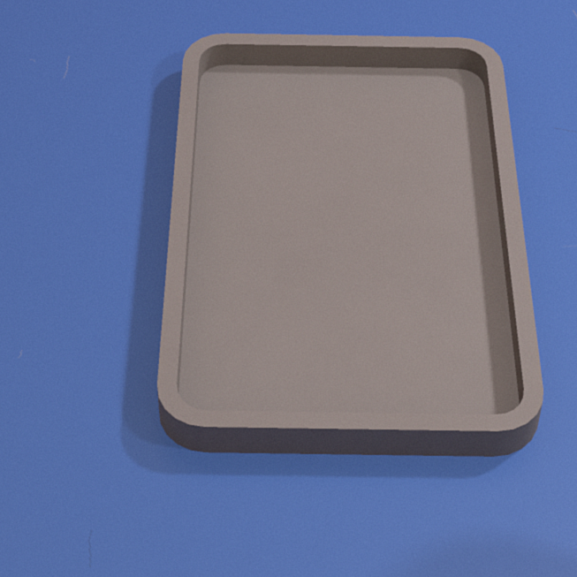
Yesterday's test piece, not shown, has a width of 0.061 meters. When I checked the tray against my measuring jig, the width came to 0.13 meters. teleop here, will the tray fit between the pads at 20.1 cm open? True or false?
true

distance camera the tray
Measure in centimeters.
~61.8 cm

